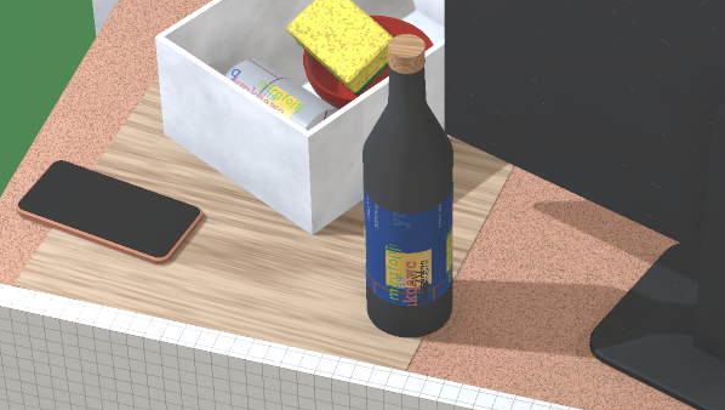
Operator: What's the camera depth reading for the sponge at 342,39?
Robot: About 2.57 m.
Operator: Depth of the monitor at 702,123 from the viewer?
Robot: About 2.25 m.
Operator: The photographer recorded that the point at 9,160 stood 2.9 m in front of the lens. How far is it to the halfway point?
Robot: 1.45 m.
